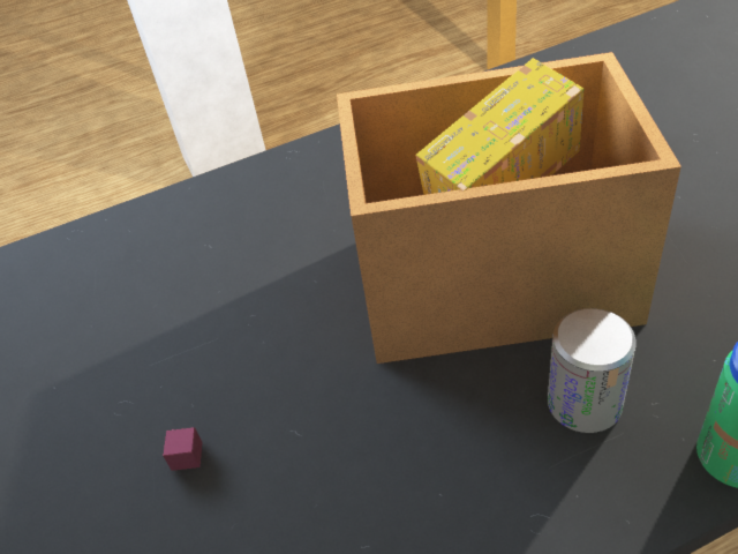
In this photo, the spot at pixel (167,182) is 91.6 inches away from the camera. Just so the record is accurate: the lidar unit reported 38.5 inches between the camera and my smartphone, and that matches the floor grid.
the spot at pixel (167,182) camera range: 91.6 inches
